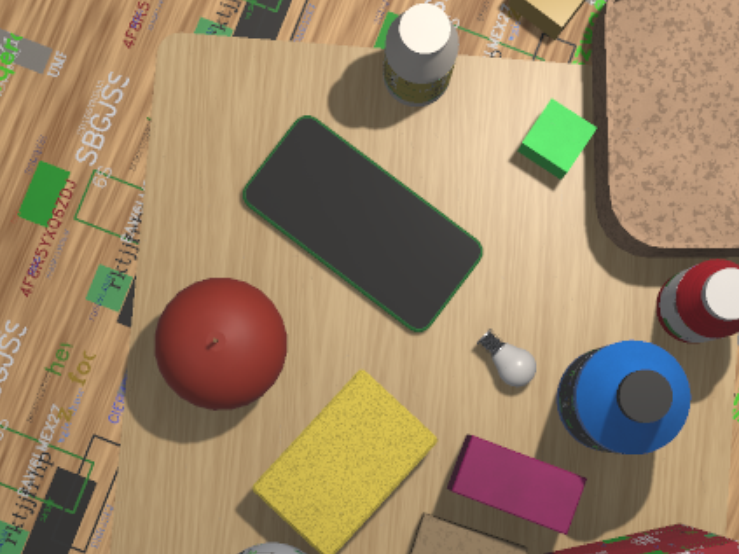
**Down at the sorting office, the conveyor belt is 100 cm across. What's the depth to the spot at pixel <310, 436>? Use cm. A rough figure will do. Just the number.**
108

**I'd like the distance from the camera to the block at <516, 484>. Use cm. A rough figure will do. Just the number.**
106

